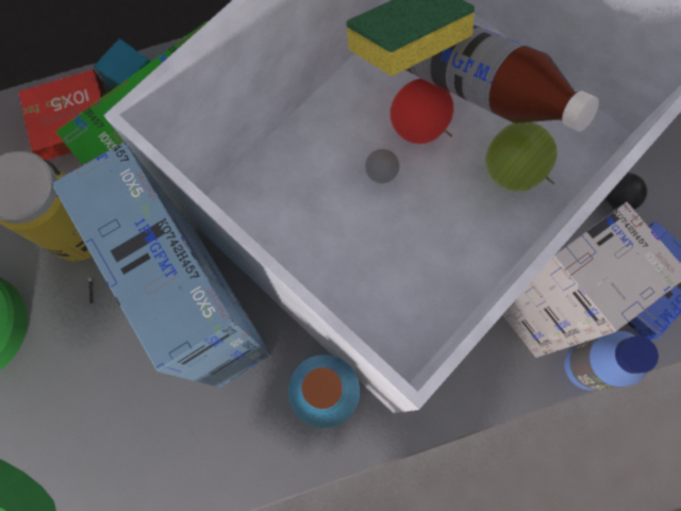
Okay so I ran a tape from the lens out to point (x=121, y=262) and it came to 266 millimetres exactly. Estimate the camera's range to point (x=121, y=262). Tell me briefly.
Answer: 266 millimetres, going by the figure you gave.
